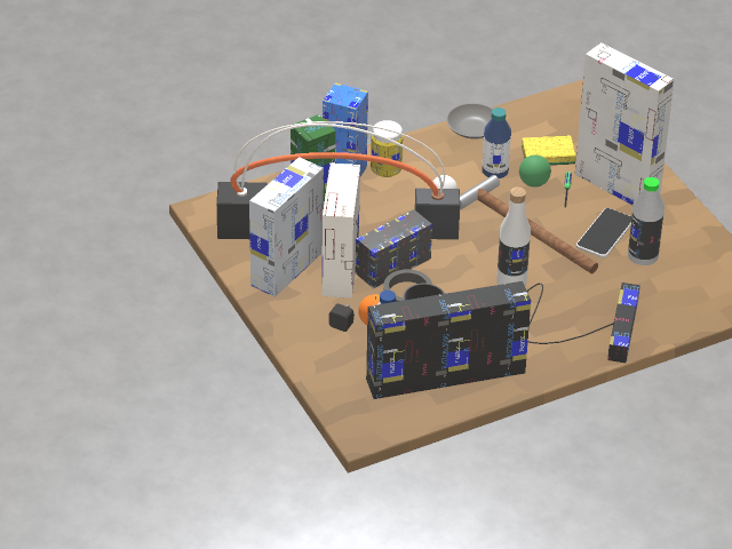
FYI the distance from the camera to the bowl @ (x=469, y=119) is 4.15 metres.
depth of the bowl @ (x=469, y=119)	4.15 metres
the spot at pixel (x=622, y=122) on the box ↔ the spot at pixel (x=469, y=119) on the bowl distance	0.32 metres
